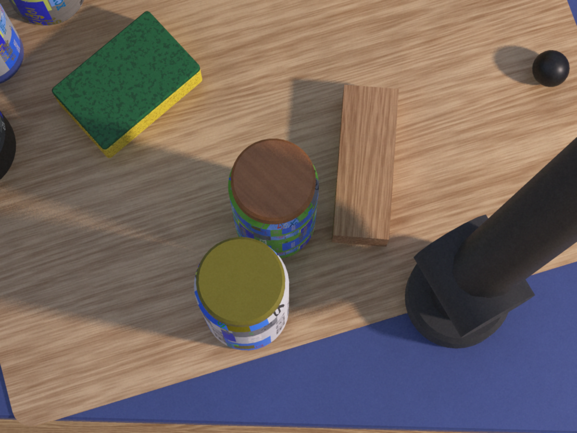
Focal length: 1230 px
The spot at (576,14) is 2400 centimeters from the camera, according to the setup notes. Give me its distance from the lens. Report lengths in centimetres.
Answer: About 104.5 centimeters, going by the photo. Is 2400 centimeters a typo?
